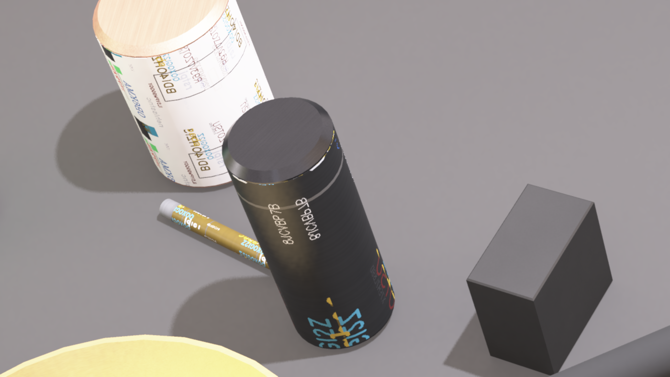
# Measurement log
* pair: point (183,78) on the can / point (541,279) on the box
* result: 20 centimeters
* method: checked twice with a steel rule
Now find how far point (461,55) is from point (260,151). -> 20.7 centimeters
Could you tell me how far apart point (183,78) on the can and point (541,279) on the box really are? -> 20 centimeters
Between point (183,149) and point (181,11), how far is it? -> 7.1 centimeters
